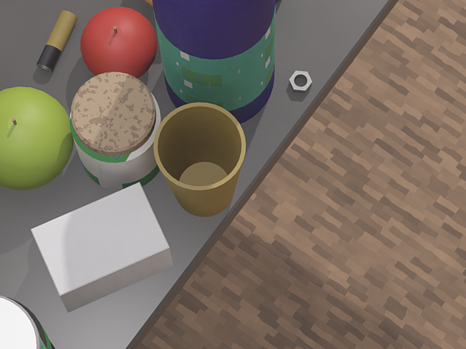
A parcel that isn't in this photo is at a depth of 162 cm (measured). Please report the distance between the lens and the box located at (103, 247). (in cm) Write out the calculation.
Real size ≈ 8.9 cm
Opposite edges: (48, 271), (158, 223)
Size in the image = √((158 - 48)² + (271 - 223)²) = 120 px
Focal length ≈ 1760 px
Distance = focal length × real size / size in the image = 1760 × 8.9 / 120 = 130.5 cm
